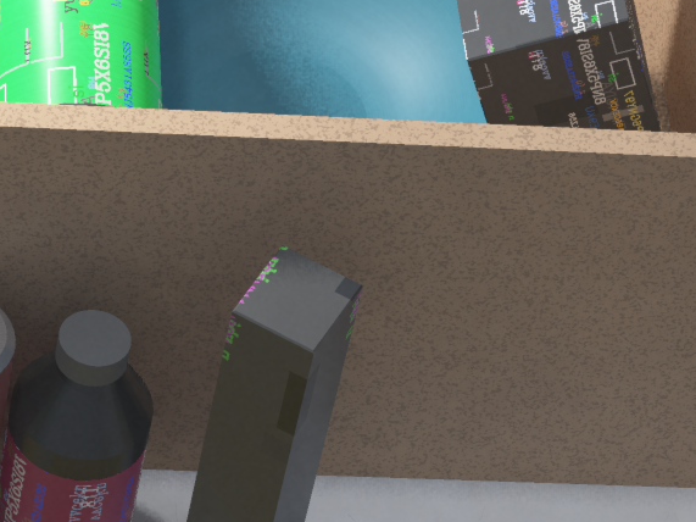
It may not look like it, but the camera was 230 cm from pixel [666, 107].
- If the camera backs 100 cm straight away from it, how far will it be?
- 330 cm
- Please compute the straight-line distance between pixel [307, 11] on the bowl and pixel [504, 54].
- 19 cm
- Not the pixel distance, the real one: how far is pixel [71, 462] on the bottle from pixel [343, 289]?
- 14 cm
